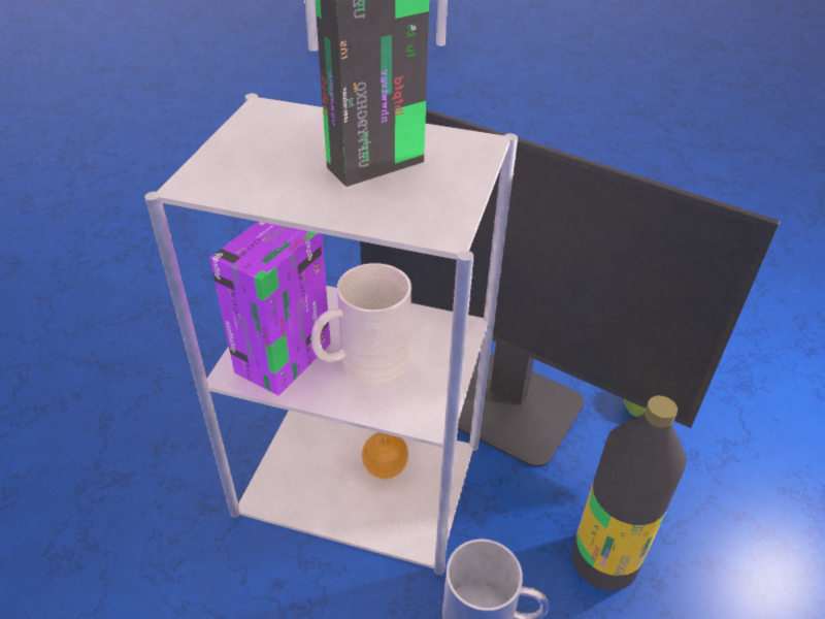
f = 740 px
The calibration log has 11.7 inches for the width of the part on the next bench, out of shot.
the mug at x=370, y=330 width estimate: 4 inches.
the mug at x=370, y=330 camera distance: 31.2 inches.
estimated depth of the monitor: 37 inches.
